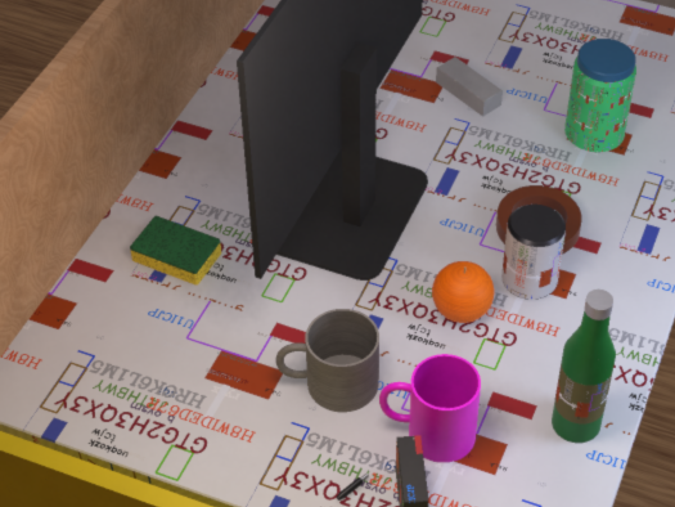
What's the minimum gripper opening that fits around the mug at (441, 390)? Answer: Looks like 0.4 feet.
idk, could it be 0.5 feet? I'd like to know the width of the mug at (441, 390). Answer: 0.4 feet, roughly.
